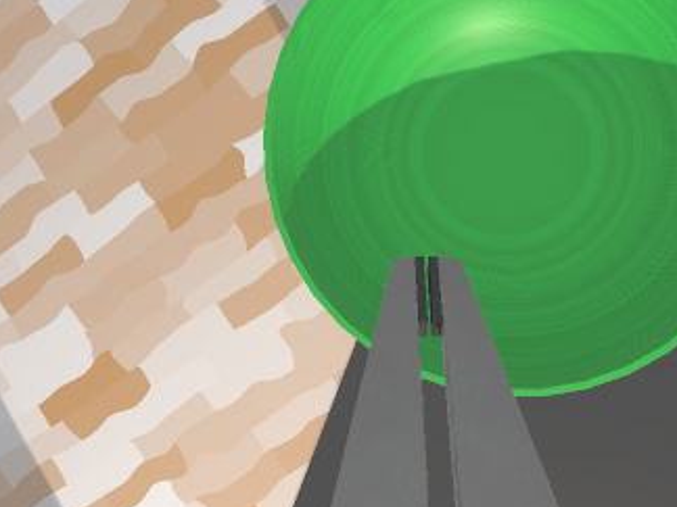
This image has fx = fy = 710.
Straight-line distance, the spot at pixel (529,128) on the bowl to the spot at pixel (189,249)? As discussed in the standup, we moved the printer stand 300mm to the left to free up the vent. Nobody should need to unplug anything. I'd say 188mm.
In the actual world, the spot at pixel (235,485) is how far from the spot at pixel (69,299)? I'd say 136mm.
